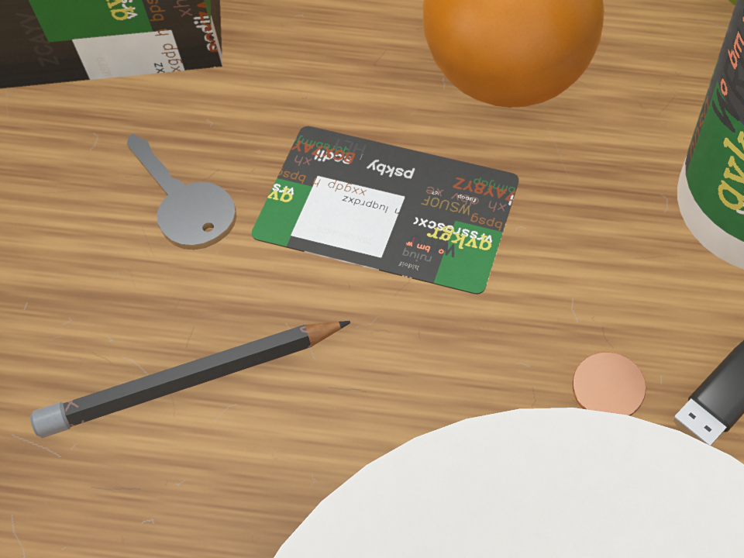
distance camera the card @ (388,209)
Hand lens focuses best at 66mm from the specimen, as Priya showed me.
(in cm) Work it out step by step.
Physical size ≈ 8.6 cm
Endpoints: (276, 180), (502, 235)
Size in the image = sqrt((502 - 276)^2 + (235 - 180)^2) = 233 px
Focal length ≈ 980 px
Depth = focal length * physical size / size in the image = 980 * 8.6 / 233 = 36.2 cm
